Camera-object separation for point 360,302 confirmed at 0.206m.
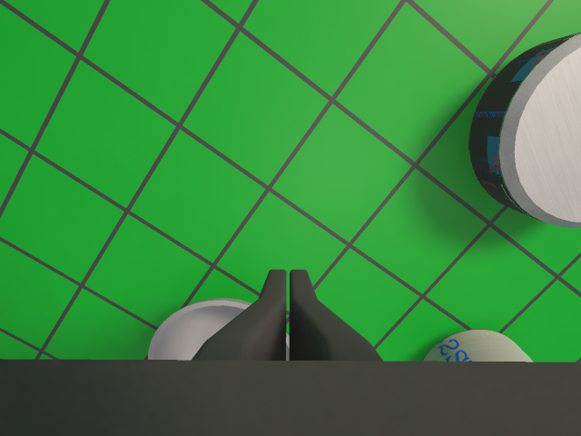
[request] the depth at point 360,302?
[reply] Using the given value, 0.206m.
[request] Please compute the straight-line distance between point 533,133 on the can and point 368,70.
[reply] Straight line: 0.077m.
